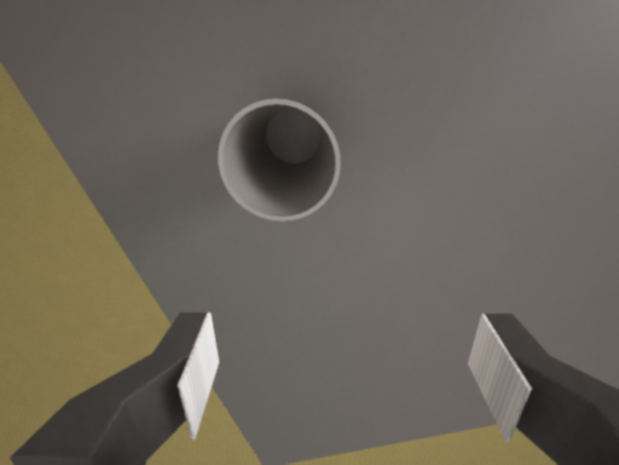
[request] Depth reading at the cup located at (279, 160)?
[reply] The depth is 32.1cm.
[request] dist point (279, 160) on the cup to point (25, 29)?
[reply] ~23.2cm
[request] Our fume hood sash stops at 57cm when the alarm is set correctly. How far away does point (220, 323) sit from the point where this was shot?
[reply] Estimated at 41.1cm.
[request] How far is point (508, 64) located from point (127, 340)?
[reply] They're about 173.8cm apart.
